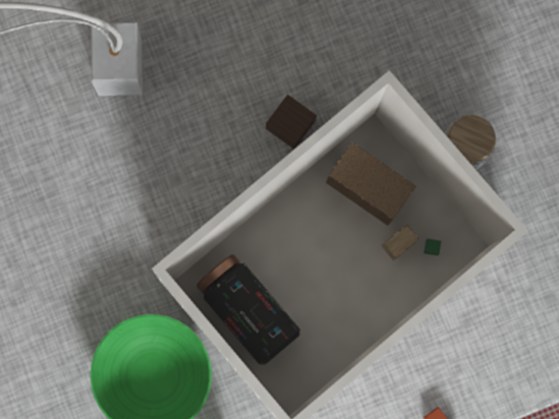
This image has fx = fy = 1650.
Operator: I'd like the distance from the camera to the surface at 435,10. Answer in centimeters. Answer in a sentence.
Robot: The surface at 435,10 has a depth from the camera of 226 cm.
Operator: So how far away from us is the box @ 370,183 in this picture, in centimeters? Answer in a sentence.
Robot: Measured from the camera, the box @ 370,183 is 215 cm away.
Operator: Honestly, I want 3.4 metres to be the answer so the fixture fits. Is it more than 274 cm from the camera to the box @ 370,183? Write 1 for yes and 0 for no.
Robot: 0
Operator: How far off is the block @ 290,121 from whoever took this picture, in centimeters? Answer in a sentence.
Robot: The camera sees the block @ 290,121 at a depth of 219 cm.
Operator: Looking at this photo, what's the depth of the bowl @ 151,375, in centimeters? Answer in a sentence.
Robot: The scene depth at the bowl @ 151,375 is 219 cm.
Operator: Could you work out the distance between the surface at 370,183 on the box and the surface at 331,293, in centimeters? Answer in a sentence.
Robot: The Euclidean distance from the surface at 370,183 on the box to the surface at 331,293 measures 17 cm.
